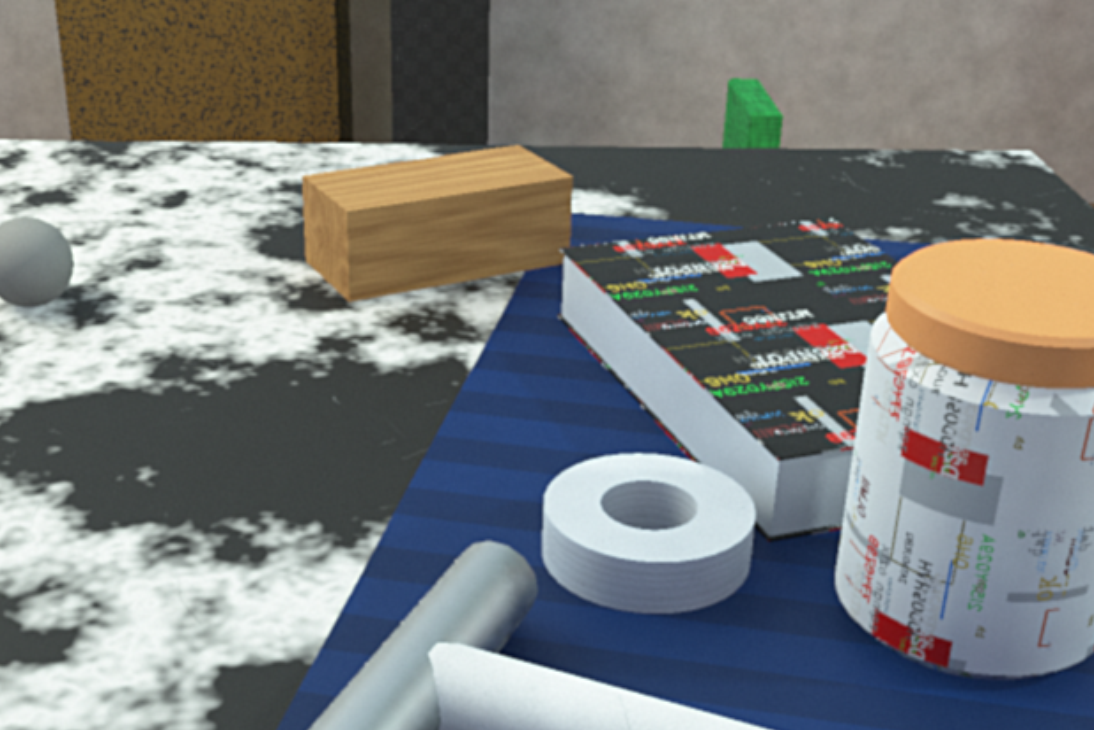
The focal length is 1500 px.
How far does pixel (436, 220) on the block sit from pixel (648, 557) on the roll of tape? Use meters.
Around 0.271 m, point to point.
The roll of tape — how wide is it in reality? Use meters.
Around 0.065 m, I'd say.
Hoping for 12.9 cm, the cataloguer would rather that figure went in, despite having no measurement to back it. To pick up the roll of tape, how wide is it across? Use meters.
About 0.065 m across.
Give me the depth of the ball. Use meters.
The depth is 0.645 m.
